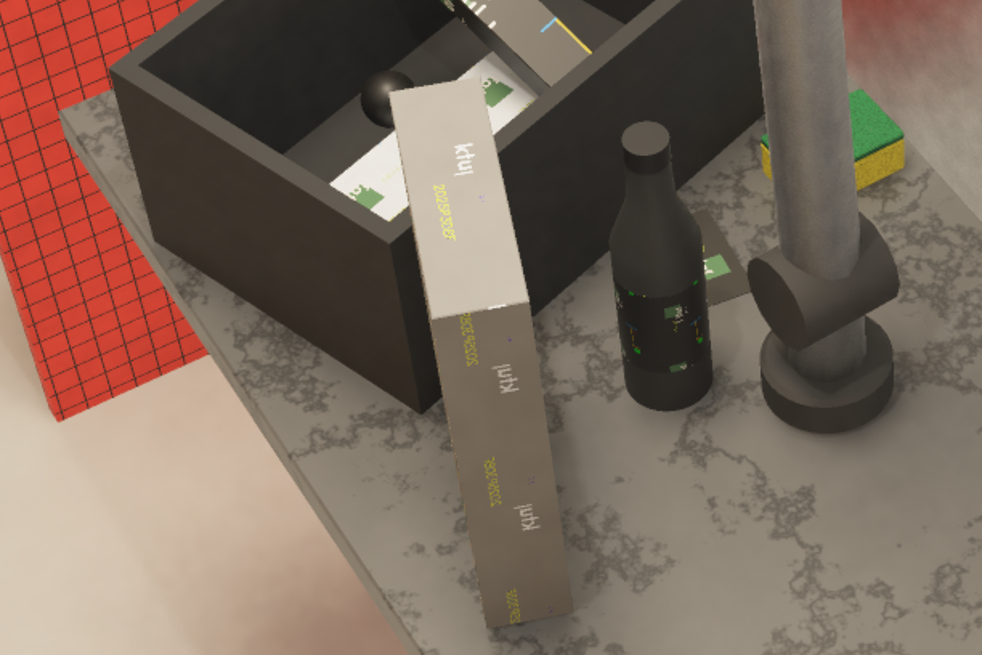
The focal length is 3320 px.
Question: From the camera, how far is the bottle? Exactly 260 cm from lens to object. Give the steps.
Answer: Depth = 260.0 cm (as stated)
There's nothing to calculate: the depth is 260.0 cm.
